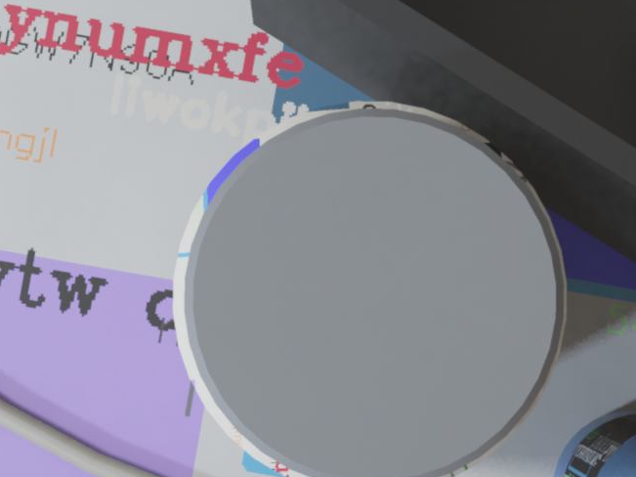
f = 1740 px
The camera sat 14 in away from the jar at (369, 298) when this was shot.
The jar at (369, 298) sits 14 in from the camera.
